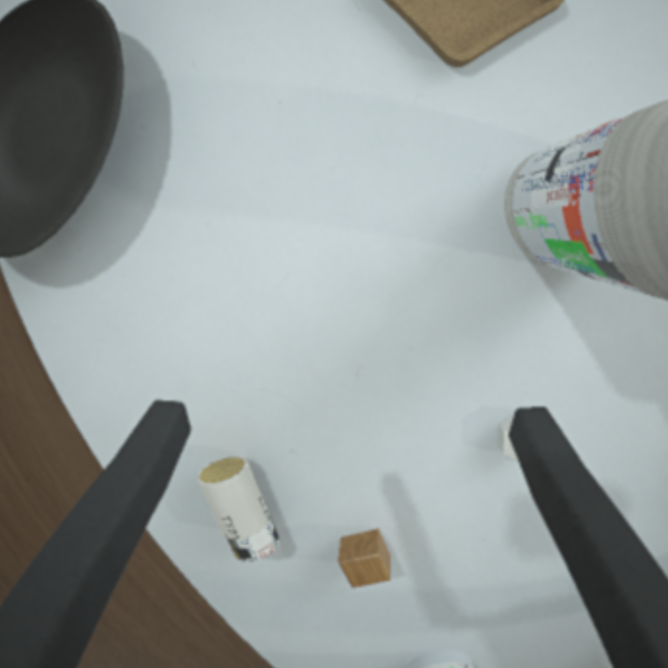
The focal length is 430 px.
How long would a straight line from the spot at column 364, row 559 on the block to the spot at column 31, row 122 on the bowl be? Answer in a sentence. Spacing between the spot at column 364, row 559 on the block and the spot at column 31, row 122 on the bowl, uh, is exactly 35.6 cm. No need to estimate: it's 35.6 cm.
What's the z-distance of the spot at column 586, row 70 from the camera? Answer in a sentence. It's 17.8 cm away.
